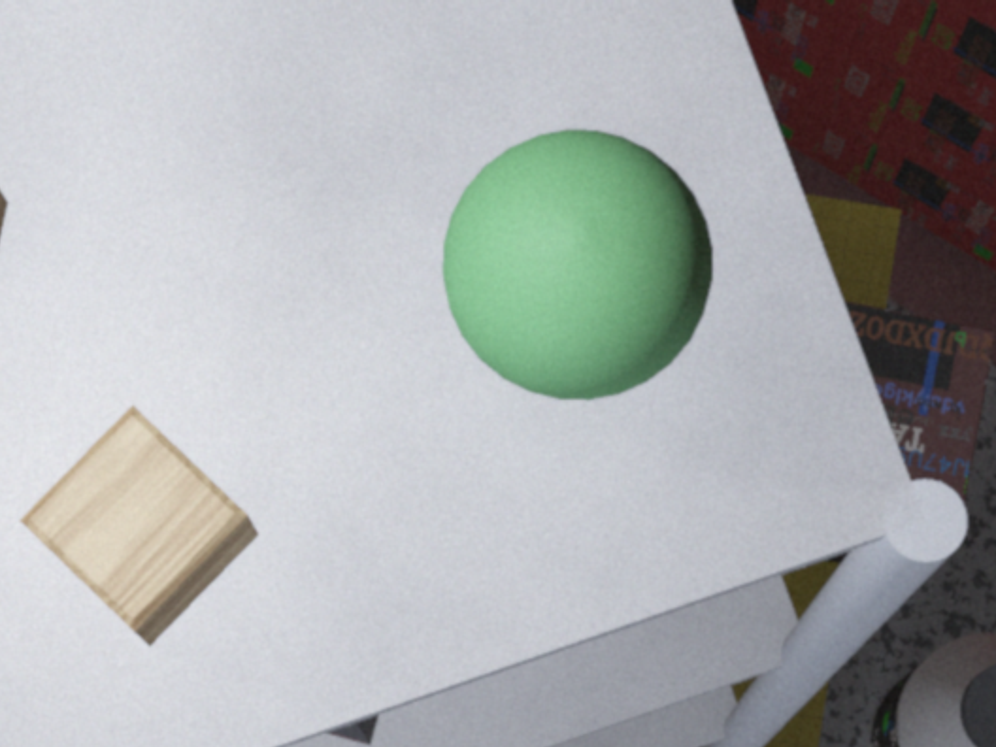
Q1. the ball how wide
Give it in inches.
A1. 1.6 in.

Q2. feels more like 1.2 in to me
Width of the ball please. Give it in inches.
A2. 1.6 in.

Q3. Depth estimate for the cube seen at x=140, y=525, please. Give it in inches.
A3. 20.3 in.

